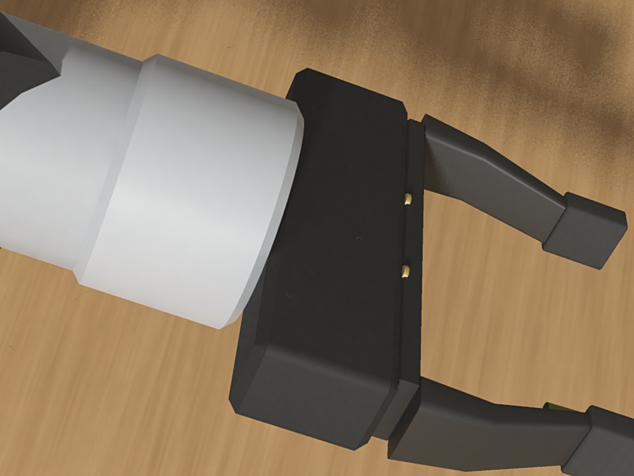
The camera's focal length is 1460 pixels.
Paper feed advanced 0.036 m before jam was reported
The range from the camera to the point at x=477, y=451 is 0.378 m.
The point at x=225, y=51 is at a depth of 0.699 m.
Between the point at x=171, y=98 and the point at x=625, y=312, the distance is 0.293 m.
